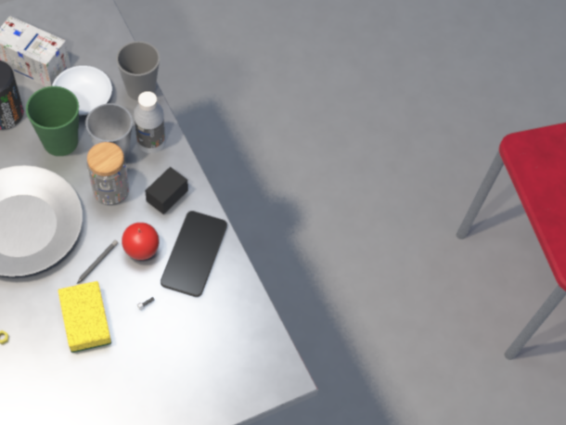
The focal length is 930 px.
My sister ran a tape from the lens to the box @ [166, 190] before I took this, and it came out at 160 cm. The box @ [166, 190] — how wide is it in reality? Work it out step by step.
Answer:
Distance: about 160.0 cm, as given
Edge pixels: (151, 206), (181, 175)
Size in pixels = sqrt((181 - 151)^2 + (206 - 175)^2) = 43 px
True size = distance * size in pixels / focal length = 160.0 * 43 / 930 = 7.4 cm
